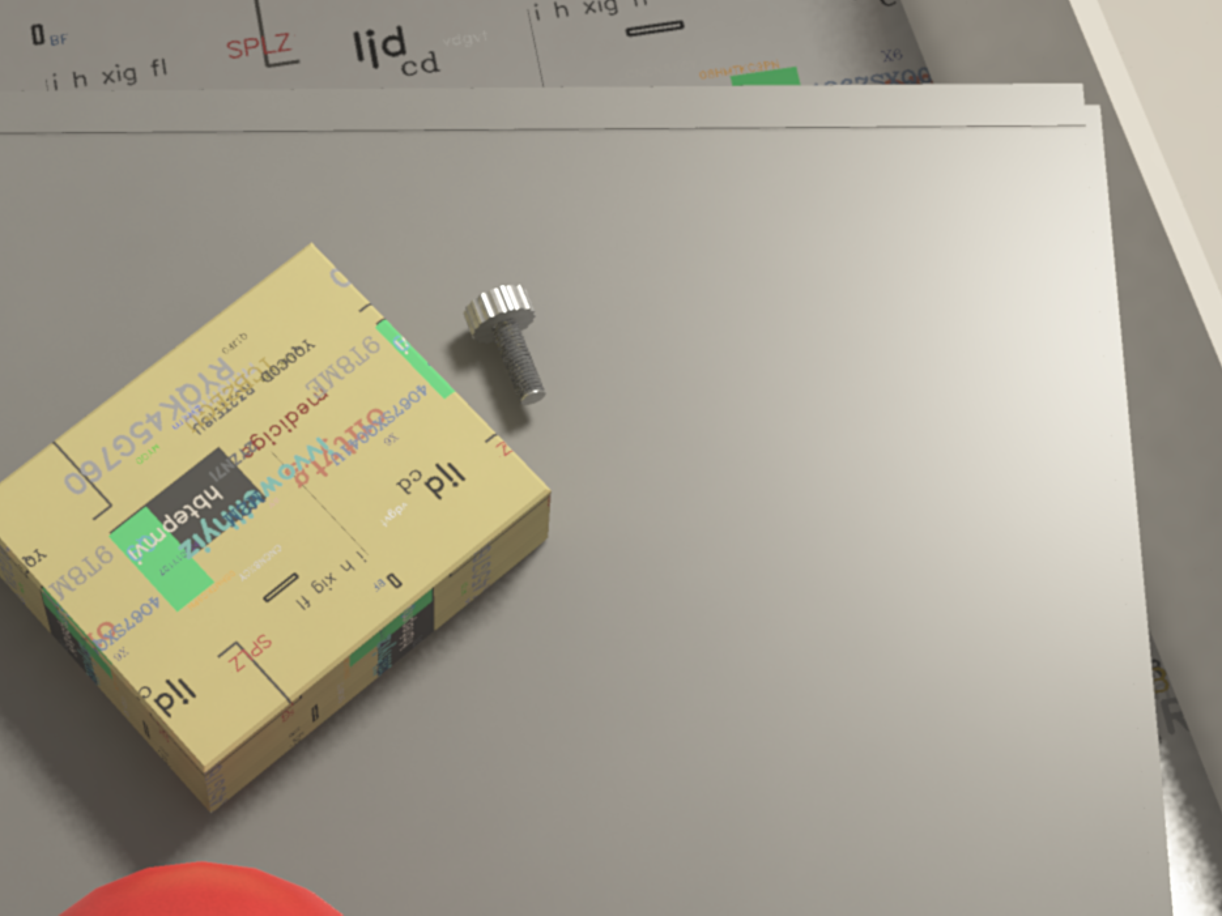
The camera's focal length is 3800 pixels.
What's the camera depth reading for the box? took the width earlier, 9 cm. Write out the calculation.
Physical size ≈ 9.0 cm (from the question)
Endpoints: (81, 667), (438, 375)
Apparent size = √((438 - 81)² + (667 - 375)²) = 461 px
Distance = focal length · physical size / apparent size = 3800 · 9.0 / 461 = 74.2 cm
